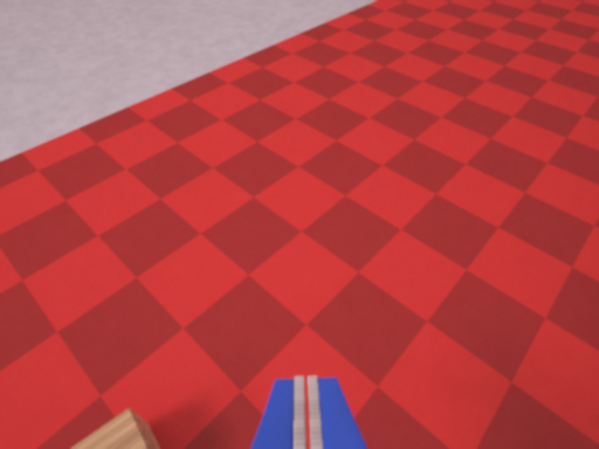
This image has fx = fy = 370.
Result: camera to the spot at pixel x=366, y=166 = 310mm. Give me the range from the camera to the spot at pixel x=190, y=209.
275mm
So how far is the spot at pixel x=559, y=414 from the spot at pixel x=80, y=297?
273mm
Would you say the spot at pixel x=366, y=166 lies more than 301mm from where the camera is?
Yes
